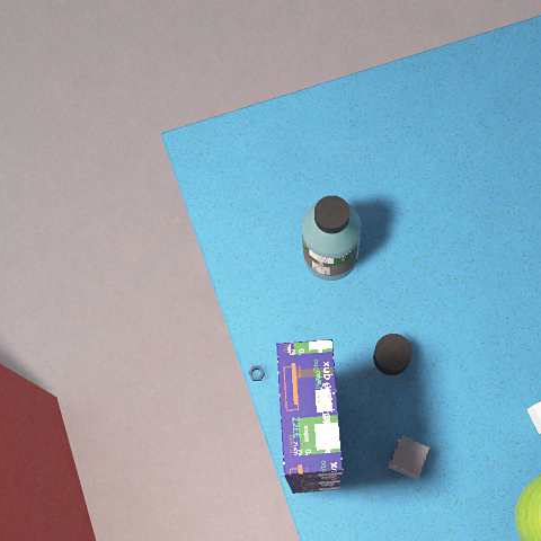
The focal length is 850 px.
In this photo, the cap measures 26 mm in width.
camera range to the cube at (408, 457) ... 552 mm
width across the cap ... 26 mm
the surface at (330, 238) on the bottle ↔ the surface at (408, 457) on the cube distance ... 151 mm
